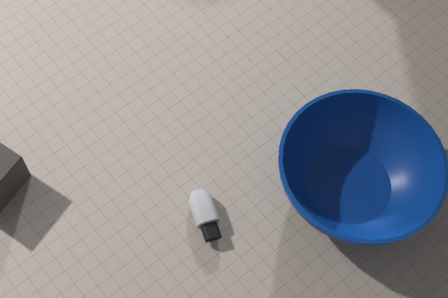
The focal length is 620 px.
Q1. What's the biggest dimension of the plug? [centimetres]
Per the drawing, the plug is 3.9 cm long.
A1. It's 3.9 cm, as stated.

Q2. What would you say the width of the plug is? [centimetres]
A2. 1.7 cm wide.

